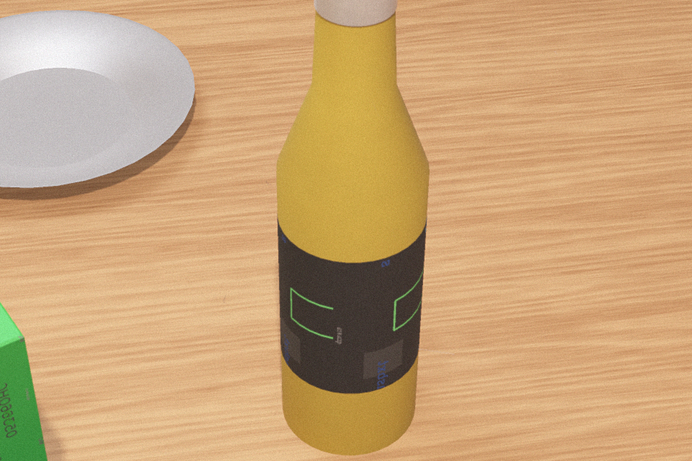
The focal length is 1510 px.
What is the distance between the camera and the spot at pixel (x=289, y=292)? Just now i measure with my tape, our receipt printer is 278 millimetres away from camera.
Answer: Approximately 613 millimetres
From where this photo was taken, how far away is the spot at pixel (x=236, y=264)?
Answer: Approximately 751 millimetres
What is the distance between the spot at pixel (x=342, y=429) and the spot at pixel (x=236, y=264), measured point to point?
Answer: Approximately 134 millimetres
